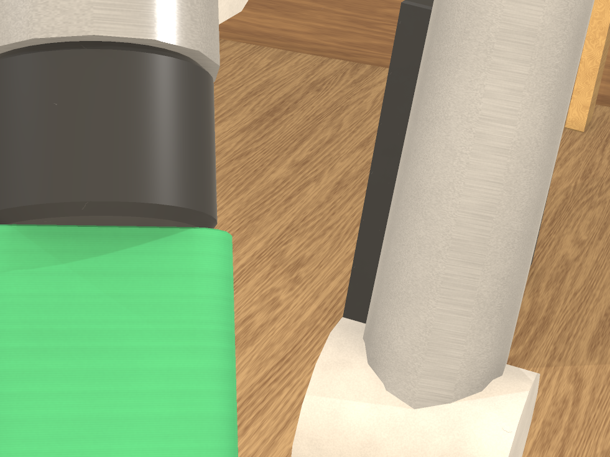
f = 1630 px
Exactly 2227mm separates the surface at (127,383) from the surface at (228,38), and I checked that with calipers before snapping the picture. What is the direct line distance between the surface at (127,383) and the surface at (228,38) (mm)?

2227

